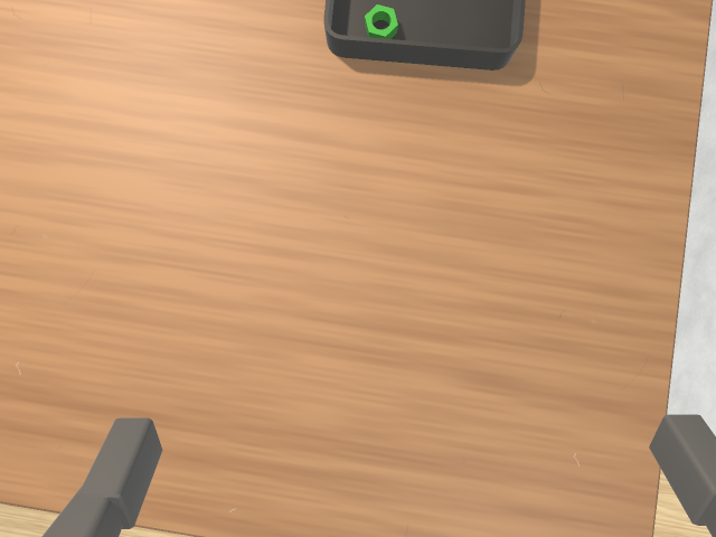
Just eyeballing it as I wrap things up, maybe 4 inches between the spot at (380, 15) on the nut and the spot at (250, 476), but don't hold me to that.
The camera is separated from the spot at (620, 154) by 11 inches.
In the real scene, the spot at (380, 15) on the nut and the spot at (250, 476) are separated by 10 inches, point to point.
